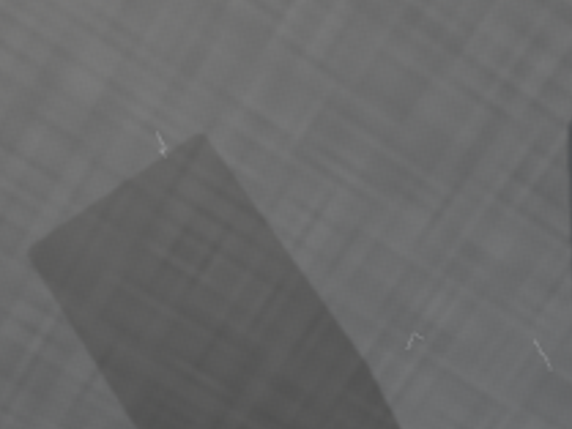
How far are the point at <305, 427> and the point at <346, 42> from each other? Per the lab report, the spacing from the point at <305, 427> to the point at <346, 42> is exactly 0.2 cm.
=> 0.2 cm can't be right. It looks like about 6.5 cm.
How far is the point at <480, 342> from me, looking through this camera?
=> 21 cm
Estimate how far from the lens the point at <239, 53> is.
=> 20.3 cm
